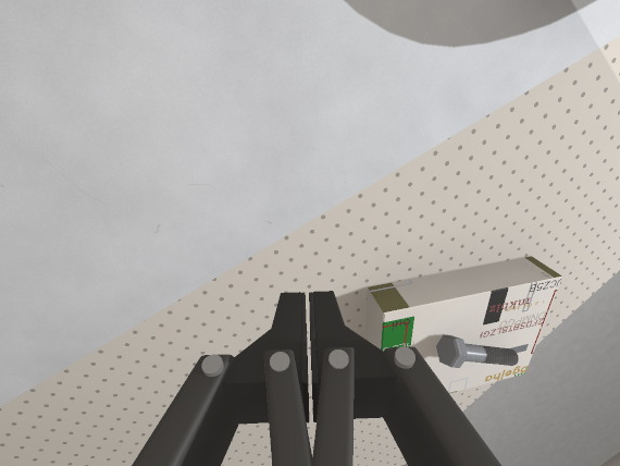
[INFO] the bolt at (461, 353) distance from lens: 213 mm.
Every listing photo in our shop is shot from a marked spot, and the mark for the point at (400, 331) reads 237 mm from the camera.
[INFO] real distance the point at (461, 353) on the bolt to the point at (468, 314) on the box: 29 mm.
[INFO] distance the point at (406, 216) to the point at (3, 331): 265 mm.
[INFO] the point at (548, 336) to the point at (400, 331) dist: 2435 mm.
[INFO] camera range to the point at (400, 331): 237 mm.
